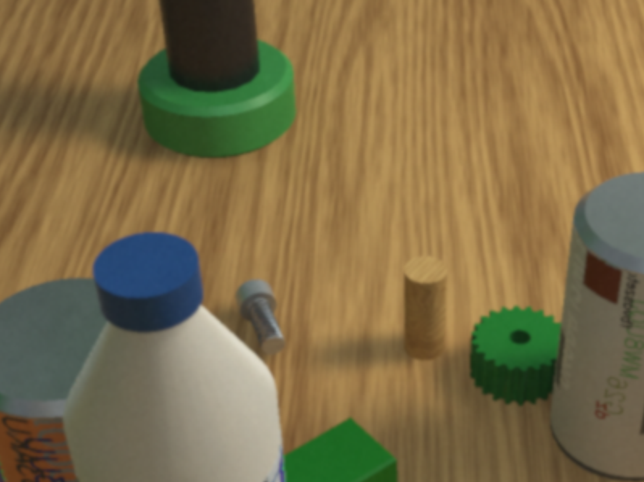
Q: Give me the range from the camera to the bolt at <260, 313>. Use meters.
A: 0.595m
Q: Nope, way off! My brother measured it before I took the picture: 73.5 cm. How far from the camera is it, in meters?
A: 0.735m
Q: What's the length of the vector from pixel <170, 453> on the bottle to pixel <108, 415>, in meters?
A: 0.027m
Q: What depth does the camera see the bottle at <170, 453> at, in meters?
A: 0.443m
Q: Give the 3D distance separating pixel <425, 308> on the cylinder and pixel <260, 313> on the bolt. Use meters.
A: 0.103m
